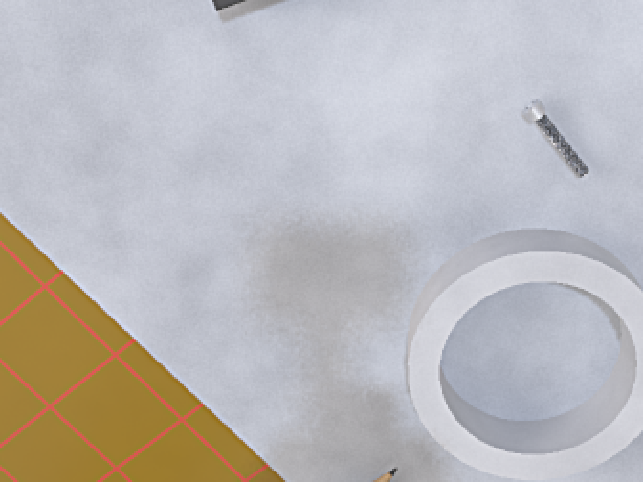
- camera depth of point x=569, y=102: 30.6 cm
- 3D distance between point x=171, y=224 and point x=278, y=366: 7.5 cm
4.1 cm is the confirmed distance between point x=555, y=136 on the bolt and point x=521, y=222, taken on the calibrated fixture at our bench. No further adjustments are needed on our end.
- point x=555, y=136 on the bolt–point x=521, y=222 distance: 4.1 cm
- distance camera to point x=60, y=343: 39.4 cm
